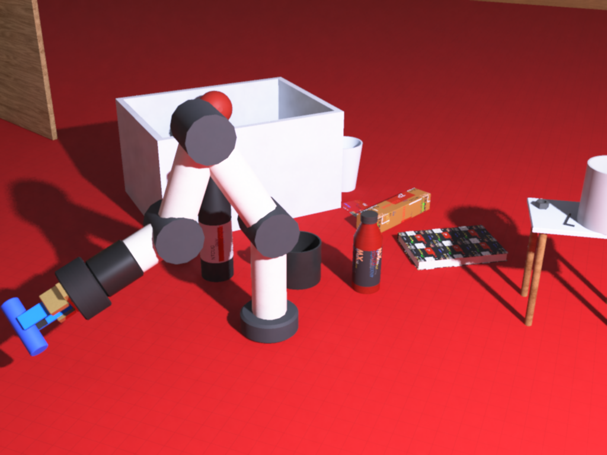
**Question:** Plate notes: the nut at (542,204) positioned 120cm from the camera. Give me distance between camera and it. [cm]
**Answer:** 120

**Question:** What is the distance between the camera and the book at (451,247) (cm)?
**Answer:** 143.4

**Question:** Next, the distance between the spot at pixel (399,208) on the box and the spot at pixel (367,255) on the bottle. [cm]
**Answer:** 29.5

